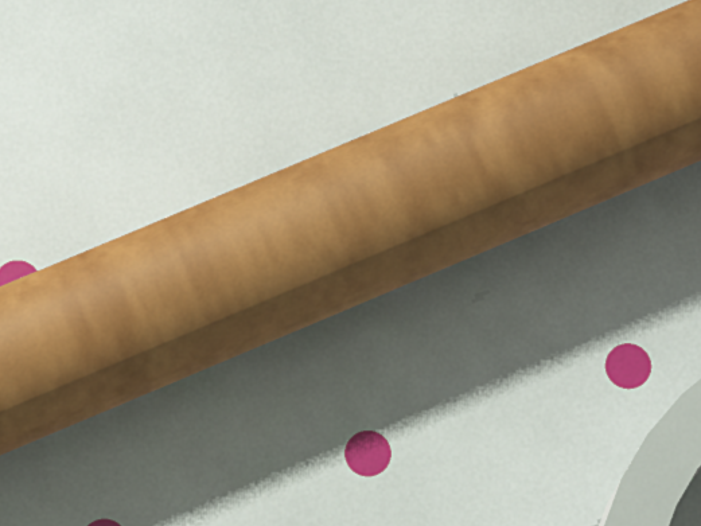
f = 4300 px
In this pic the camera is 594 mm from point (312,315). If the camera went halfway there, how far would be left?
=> 297 mm
